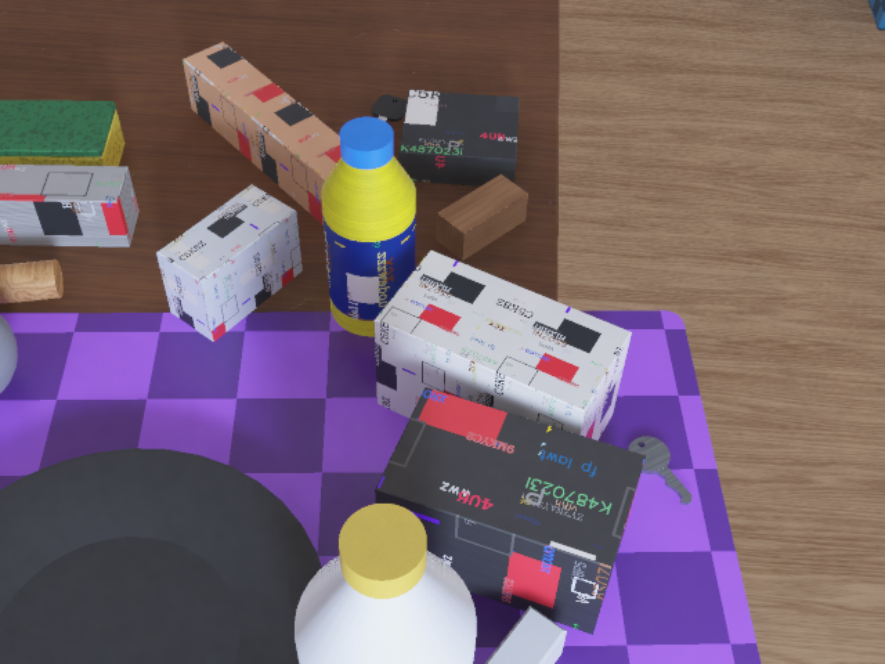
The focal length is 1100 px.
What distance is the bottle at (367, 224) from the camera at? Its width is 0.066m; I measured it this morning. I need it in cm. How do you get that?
Physical size = 6.6 cm (your figure)
Endpoints: (324, 226), (415, 226)
Size in pixels = 415 − 324 = 91 px
Distance from the camera = focal length × physical size / size in pixels = 1100 × 6.6 / 91 = 79.8 cm
